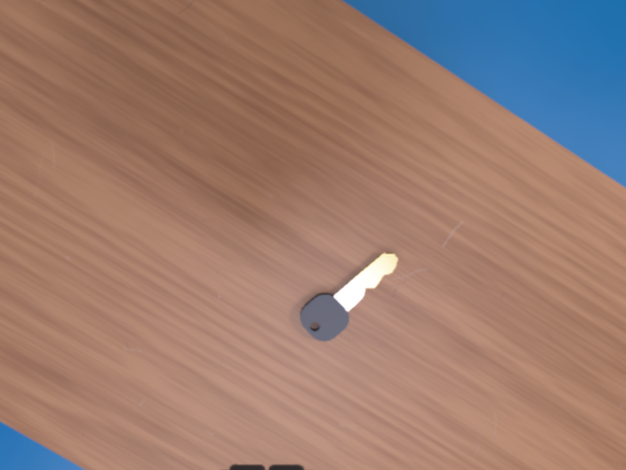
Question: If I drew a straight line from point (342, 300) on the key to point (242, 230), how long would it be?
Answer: The distance is about 5 centimetres.

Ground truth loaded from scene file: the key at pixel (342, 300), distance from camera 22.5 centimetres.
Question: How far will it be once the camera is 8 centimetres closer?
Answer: Going by the figure you gave, it's 14.5 centimetres.

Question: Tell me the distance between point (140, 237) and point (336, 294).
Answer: I get 8.4 centimetres.

